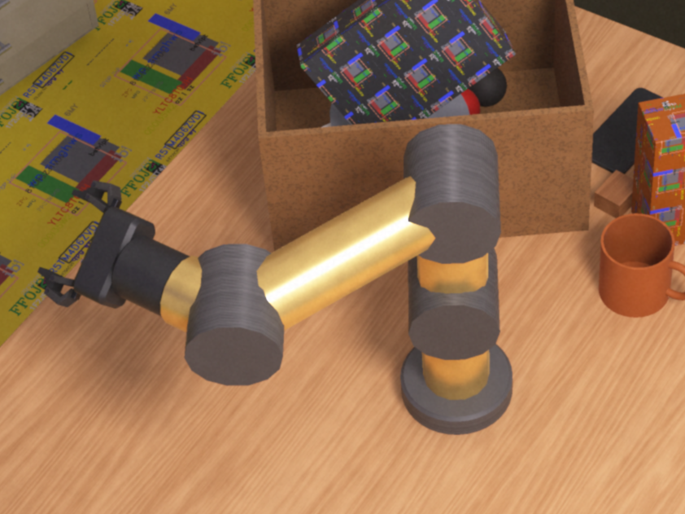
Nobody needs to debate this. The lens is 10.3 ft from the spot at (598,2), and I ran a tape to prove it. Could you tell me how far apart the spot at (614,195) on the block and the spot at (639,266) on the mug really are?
0.3 ft.
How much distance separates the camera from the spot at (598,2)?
10.3 ft.
